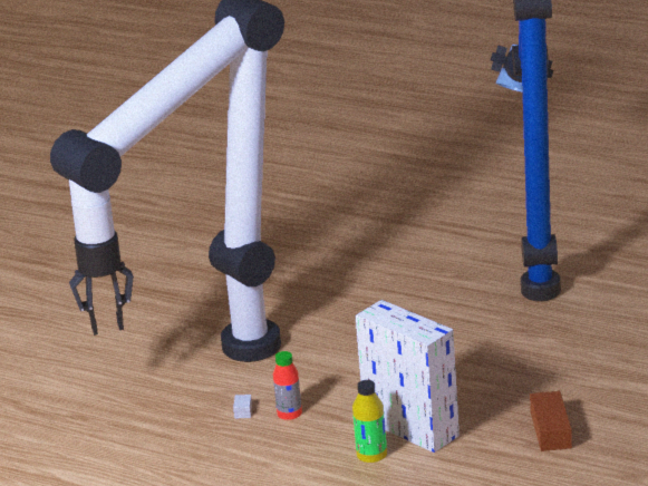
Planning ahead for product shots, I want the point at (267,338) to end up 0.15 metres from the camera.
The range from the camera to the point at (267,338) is 4.1 metres.
